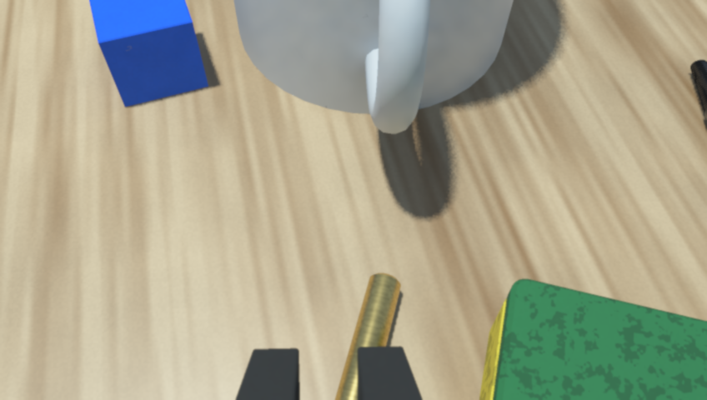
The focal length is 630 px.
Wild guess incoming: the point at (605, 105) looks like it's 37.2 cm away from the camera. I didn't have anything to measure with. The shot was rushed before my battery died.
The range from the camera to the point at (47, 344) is 14.5 cm.
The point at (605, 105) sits 19 cm from the camera.
